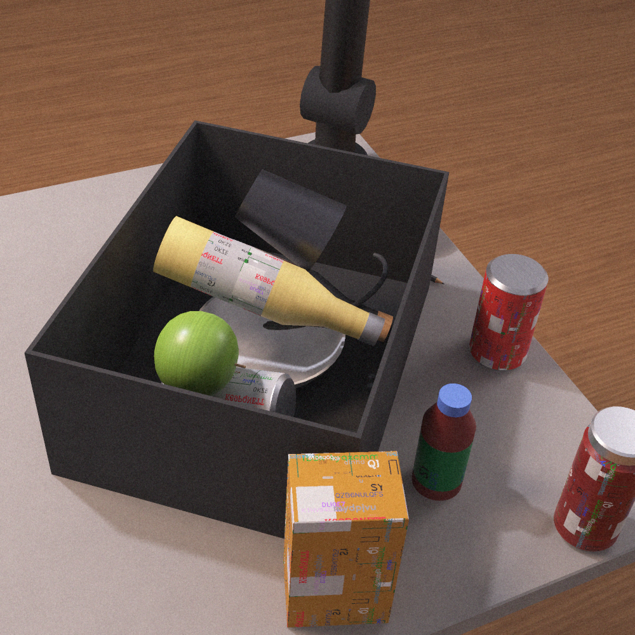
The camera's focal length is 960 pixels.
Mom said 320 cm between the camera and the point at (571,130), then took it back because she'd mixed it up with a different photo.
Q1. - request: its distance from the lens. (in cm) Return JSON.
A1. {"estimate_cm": 281.3}

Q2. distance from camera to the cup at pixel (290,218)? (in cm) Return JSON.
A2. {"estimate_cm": 97.4}

